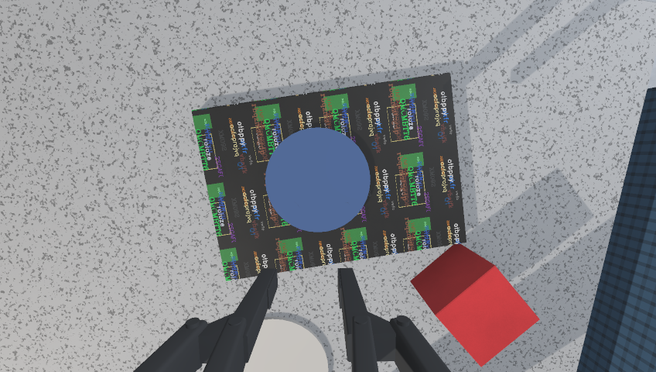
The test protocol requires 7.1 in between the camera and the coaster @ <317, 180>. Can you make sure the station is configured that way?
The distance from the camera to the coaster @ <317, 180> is 9.2 in.
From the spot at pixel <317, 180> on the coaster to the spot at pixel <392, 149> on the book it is 2.7 in.
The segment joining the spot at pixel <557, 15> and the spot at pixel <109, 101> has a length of 15.3 in.
